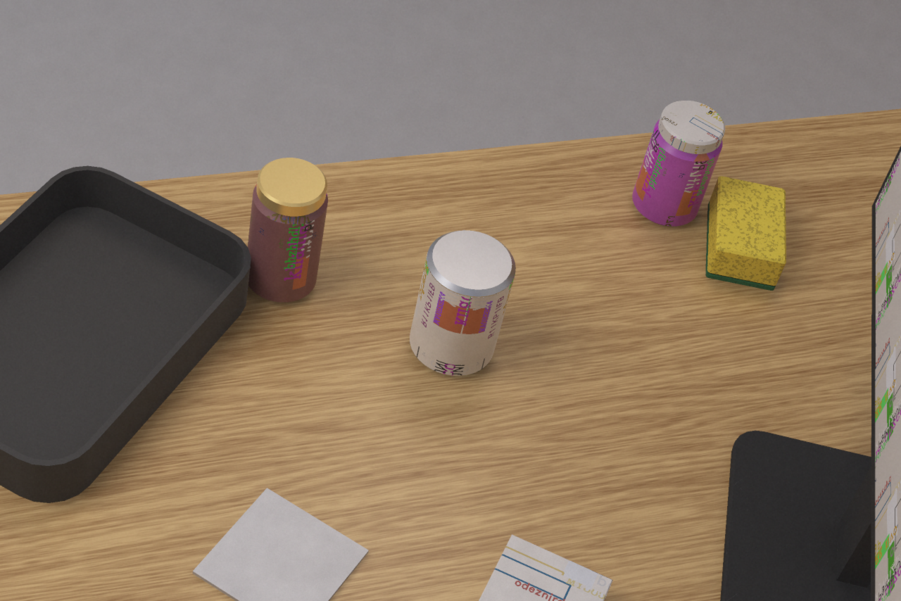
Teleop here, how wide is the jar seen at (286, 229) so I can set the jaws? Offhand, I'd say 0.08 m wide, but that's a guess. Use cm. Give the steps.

Depth ≈ 142.6 cm
Edge pixels: (250, 225), (323, 234)
Size in pixels = √((323 − 250)² + (234 − 225)²) = 74 px
Focal length ≈ 1710 px
Real size = depth × size in pixels ÷ focal length = 142.6 × 74 ÷ 1710 = 6.2 cm
